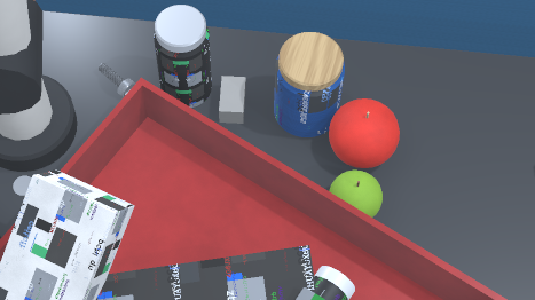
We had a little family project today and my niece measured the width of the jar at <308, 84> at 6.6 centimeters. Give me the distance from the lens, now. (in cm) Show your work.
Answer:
Actual size = 6.6 cm (your figure)
Edge pixels: (276, 83), (342, 86)
Size in the image = √((342 - 276)² + (86 - 83)²) = 66 px
Focal length ≈ 1050 px
Distance = focal length × actual size / size in the image = 1050 × 6.6 / 66 = 105.0 cm
